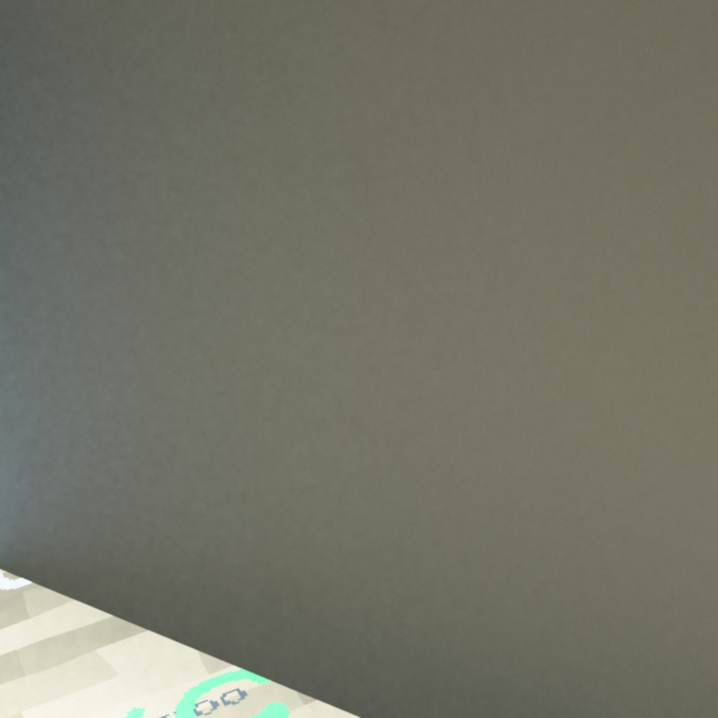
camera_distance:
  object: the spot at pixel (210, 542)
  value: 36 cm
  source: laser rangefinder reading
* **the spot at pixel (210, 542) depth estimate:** 36 cm
